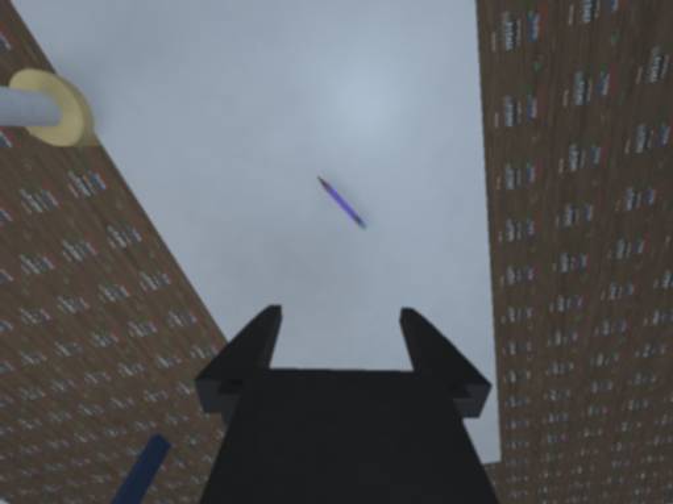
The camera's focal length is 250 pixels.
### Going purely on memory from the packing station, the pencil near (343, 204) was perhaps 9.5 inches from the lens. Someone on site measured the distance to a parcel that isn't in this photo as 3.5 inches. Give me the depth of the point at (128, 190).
52.6 inches.

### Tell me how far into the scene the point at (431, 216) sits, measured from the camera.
16.3 inches.

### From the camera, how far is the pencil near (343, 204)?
15.6 inches.

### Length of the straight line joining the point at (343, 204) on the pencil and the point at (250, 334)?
11.7 inches.

